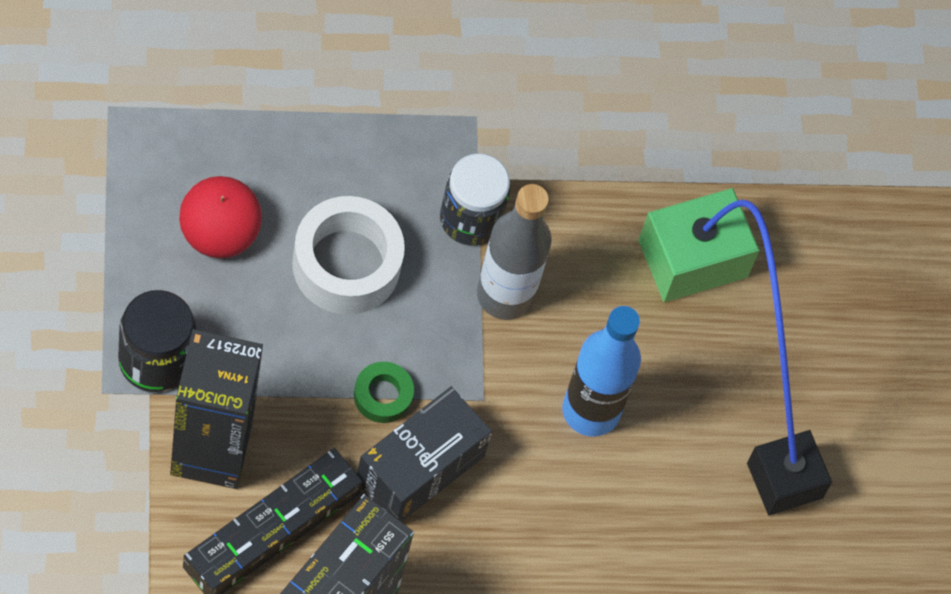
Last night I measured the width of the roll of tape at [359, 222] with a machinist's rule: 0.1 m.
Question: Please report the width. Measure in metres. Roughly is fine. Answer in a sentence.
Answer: Width-wise, the roll of tape at [359, 222] comes in at 0.1 m.

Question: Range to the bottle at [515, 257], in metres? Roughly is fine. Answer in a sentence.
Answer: Measured from the camera, the bottle at [515, 257] is 3.2 m away.

